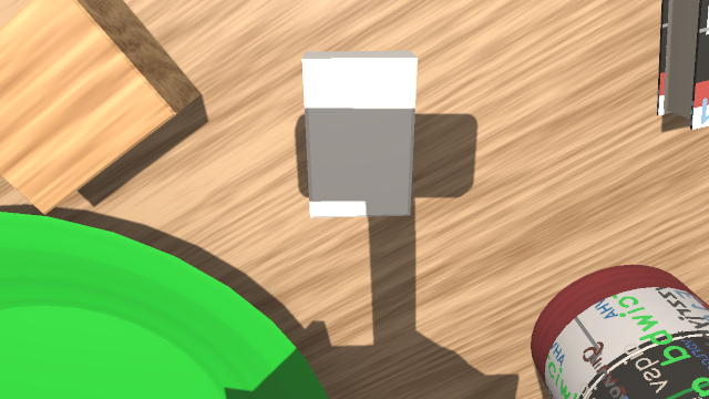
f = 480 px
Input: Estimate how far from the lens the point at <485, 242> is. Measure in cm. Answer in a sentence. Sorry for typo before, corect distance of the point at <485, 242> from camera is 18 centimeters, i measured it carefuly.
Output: Along the camera's viewing axis, the point at <485, 242> is 18 centimeters out.
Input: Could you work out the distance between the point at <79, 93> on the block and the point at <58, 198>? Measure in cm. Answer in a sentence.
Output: The 3D distance between the point at <79, 93> on the block and the point at <58, 198> comes to 3.3 centimeters.
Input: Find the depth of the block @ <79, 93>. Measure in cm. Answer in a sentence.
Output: Seen from the camera, the block @ <79, 93> lies at a depth of 12.5 centimeters.
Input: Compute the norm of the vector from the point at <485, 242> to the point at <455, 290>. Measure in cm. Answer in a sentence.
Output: Between the point at <485, 242> and the point at <455, 290>, the distance is 2.4 centimeters.
